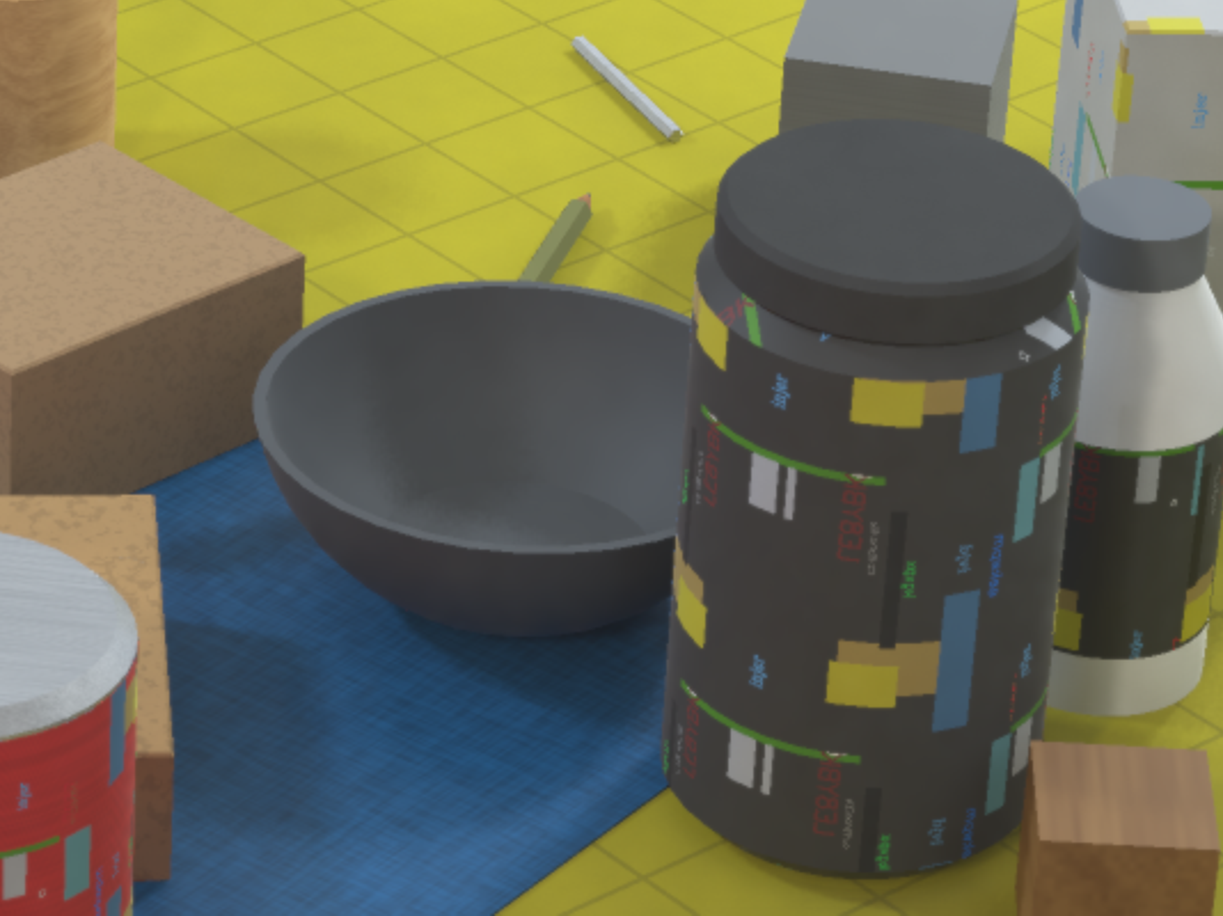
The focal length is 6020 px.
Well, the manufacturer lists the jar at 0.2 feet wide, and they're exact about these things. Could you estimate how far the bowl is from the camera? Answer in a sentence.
The depth is 3.5 feet.

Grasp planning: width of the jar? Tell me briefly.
0.2 feet wide.

